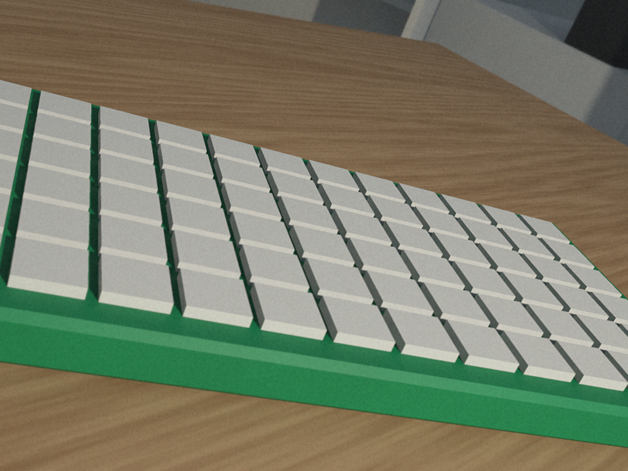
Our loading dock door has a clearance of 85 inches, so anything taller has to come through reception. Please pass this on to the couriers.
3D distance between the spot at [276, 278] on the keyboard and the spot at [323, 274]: 0.7 inches
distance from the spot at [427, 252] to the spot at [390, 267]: 1.1 inches
